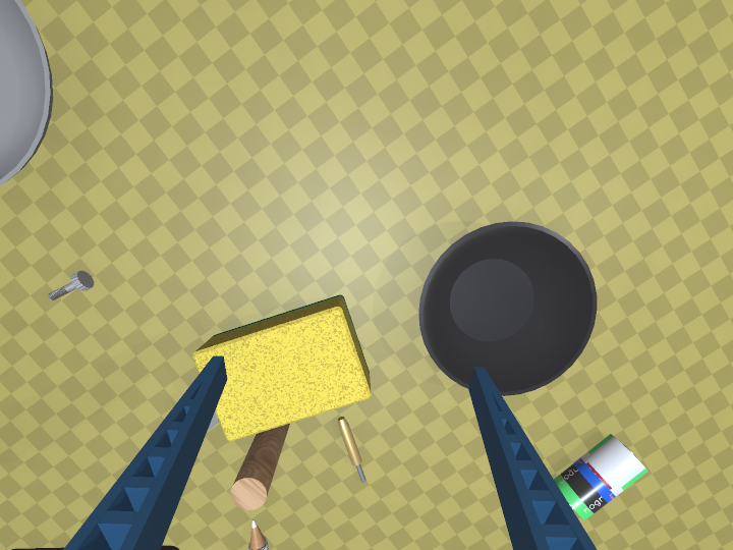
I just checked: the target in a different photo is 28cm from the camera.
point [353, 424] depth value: 31.9cm
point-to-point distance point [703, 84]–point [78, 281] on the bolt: 46.8cm
